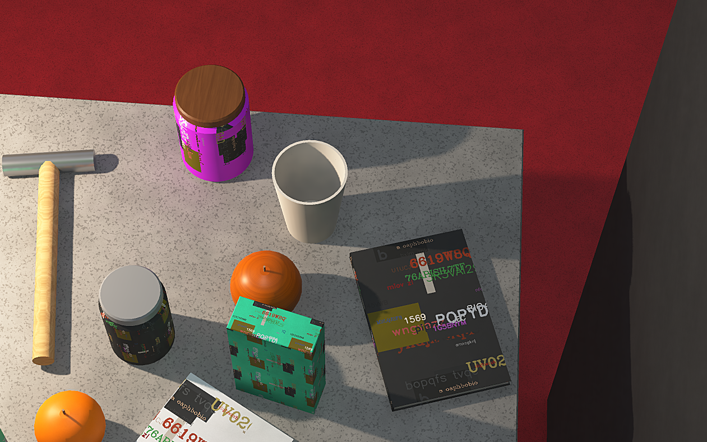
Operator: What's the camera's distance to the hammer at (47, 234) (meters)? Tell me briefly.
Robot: The depth is 1.69 meters.
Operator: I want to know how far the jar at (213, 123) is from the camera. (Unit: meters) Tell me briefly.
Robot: 1.64 meters, roughly.
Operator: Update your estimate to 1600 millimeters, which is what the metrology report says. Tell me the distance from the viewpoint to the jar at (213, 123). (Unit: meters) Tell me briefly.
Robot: It's 1.6 meters, as stated.
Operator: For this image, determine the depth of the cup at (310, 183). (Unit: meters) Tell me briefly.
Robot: 1.67 meters from the camera.
